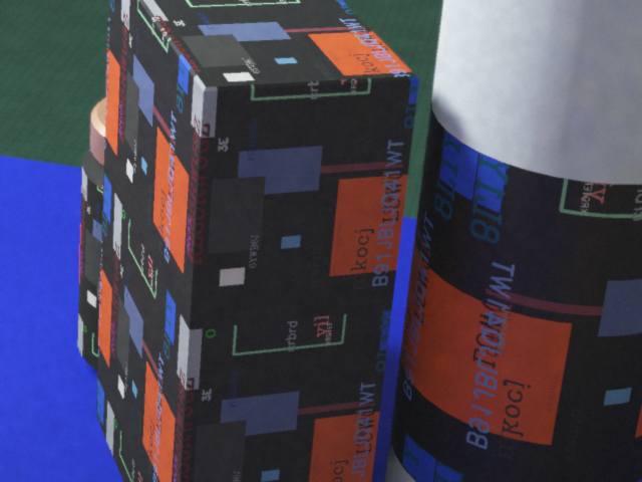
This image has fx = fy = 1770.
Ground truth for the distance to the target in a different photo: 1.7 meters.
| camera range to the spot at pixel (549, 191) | 0.48 meters |
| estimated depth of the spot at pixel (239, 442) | 0.53 meters |
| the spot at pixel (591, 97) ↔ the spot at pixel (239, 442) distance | 0.15 meters |
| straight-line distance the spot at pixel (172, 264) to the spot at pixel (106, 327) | 0.1 meters |
